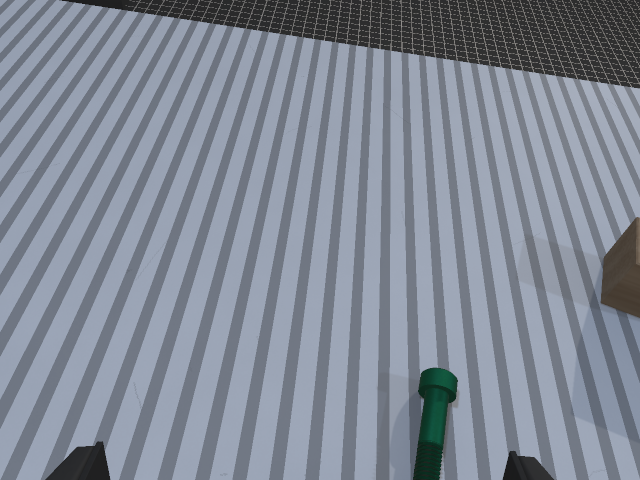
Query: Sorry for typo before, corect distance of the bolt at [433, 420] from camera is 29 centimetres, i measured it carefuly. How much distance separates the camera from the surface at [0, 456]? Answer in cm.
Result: 27 centimeters
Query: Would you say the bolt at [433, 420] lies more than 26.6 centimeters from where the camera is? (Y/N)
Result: Y
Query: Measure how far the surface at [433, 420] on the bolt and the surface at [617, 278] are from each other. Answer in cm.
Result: 17.3 centimeters
